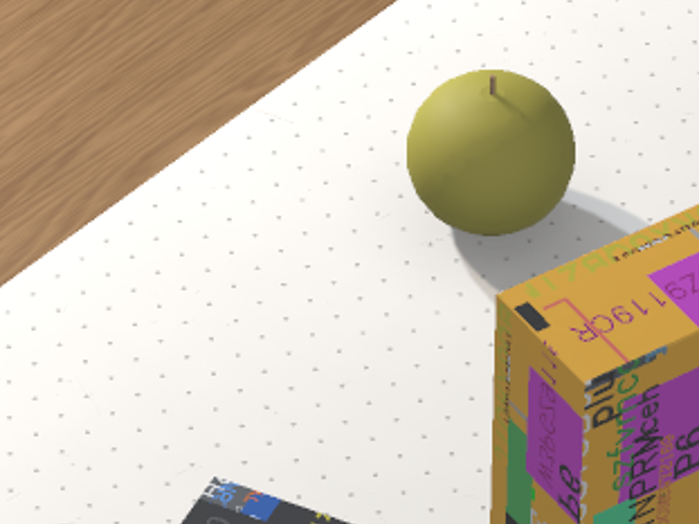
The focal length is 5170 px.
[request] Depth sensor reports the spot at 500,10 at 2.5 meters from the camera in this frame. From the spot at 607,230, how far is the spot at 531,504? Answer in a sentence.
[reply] It comes to 0.3 meters.
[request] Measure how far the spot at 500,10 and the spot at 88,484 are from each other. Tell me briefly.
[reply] 0.4 meters
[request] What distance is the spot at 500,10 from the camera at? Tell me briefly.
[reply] Based on your figure, 2.5 meters.
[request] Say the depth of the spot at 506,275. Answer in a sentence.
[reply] That's 2.4 meters.
